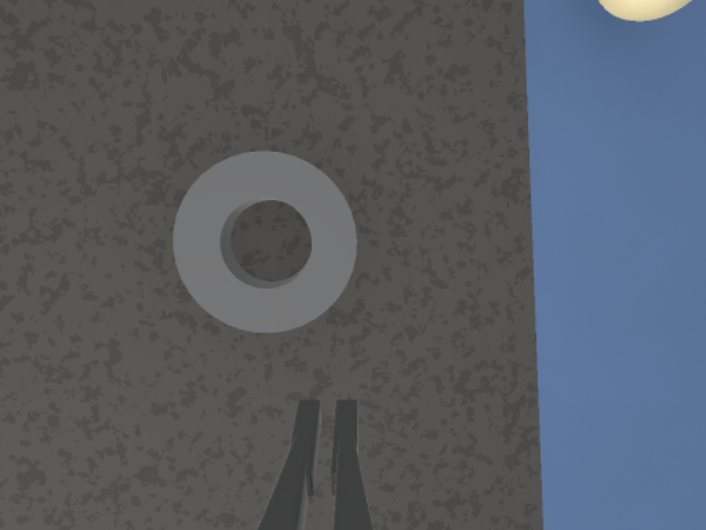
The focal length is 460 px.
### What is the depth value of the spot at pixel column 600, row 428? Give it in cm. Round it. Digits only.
20

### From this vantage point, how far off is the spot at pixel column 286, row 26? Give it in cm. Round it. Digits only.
17

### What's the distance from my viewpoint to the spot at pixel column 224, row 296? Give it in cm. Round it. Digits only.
16

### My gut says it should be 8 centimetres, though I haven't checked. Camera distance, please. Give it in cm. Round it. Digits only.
16

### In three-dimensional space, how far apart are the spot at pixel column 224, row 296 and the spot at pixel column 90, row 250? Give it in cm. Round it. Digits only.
6

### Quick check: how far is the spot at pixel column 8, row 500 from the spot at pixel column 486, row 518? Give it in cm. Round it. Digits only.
20

